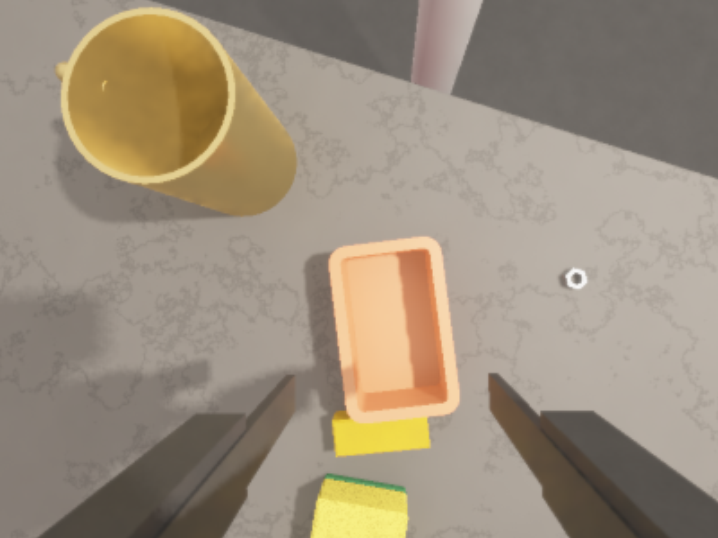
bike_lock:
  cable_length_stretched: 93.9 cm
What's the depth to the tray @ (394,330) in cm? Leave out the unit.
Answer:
25.8
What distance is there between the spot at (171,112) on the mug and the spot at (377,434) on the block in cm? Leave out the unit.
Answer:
24.6
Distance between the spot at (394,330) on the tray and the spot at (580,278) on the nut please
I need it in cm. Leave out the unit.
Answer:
13.6
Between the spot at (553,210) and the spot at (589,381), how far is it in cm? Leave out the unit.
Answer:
12.3
